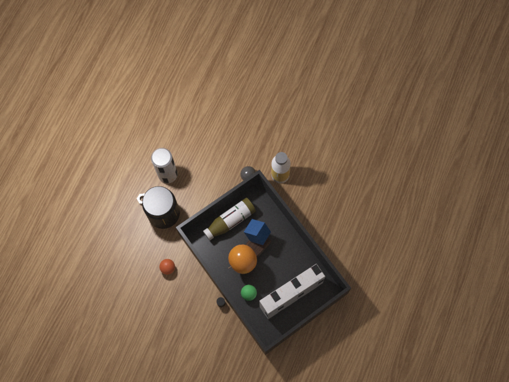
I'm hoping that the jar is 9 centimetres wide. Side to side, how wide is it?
Maybe 8 centimetres.
